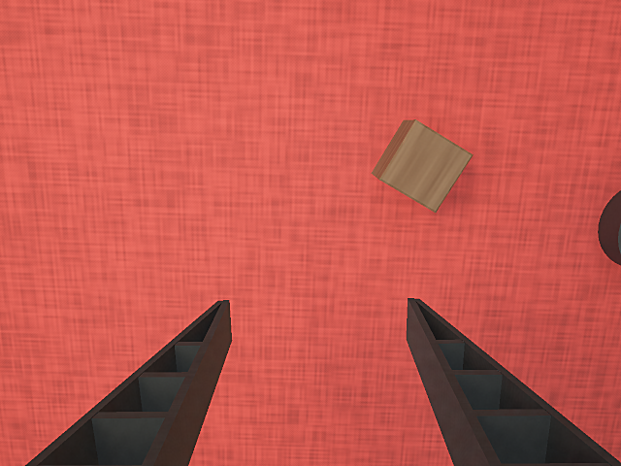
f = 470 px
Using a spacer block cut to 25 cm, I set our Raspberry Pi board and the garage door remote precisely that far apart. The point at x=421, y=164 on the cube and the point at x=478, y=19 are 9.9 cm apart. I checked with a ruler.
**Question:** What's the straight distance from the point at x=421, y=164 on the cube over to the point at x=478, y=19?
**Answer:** 9.9 cm

